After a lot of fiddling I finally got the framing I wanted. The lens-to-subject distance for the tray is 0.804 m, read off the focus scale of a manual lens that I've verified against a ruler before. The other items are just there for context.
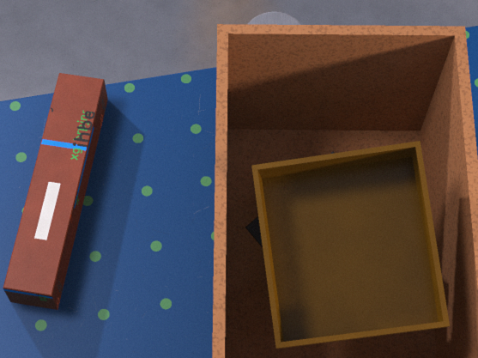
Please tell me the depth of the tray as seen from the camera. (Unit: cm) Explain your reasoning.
Depth = 80.4 cm (from the question)
So the depth is 80.4 cm.
